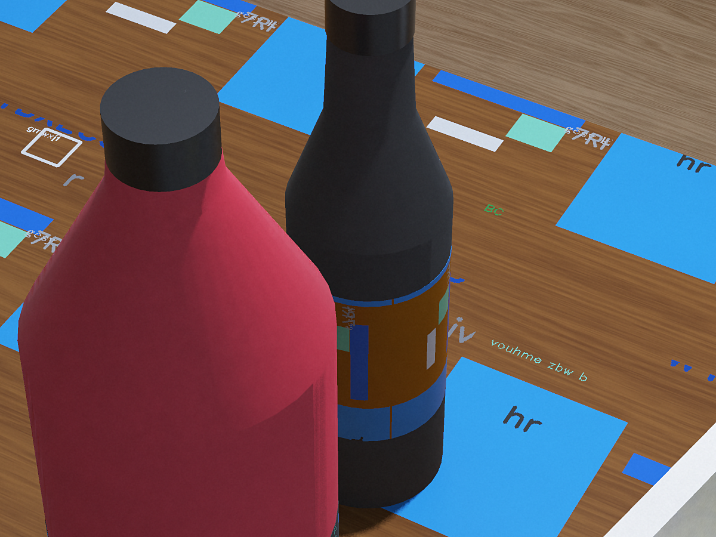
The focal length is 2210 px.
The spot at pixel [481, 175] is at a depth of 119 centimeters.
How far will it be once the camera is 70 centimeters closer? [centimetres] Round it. 49 centimeters.
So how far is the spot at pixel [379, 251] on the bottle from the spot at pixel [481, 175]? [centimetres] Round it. 29 centimeters.
